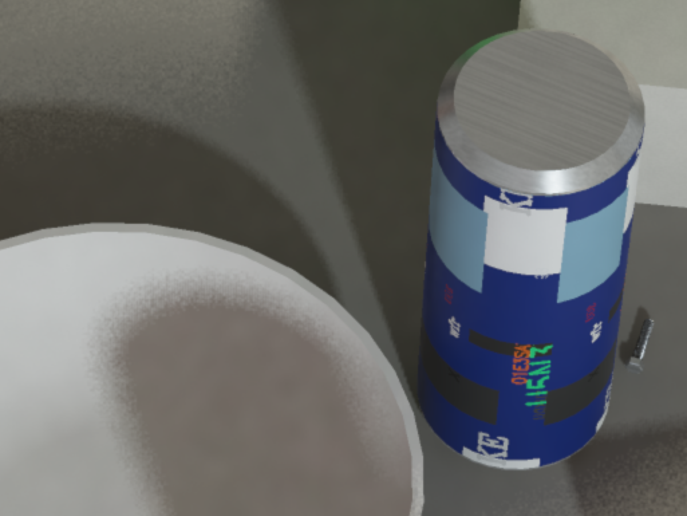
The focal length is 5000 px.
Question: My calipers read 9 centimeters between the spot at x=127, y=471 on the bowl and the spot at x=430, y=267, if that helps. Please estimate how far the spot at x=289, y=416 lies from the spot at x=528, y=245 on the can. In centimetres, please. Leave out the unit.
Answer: 10

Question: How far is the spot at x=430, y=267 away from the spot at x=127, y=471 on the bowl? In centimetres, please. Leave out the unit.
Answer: 9

